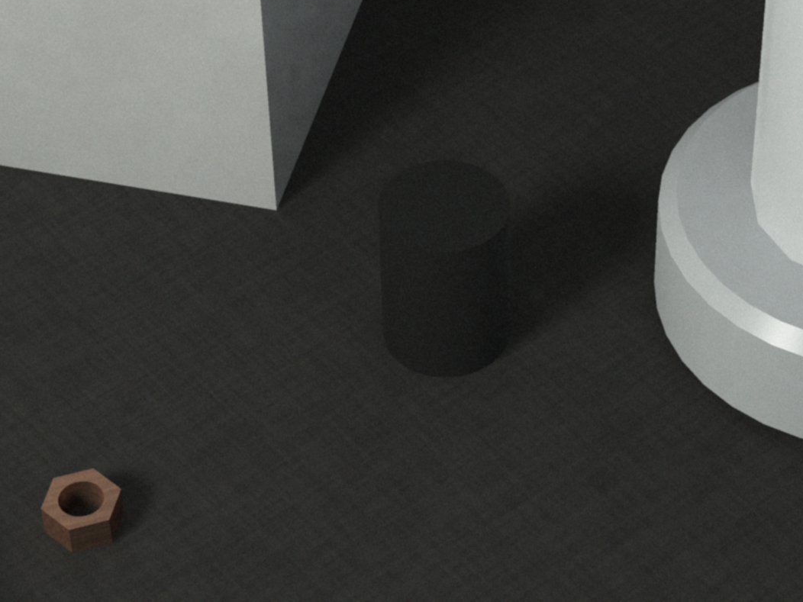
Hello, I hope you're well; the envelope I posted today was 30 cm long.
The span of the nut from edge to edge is 1.8 cm.
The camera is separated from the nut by 67.6 cm.
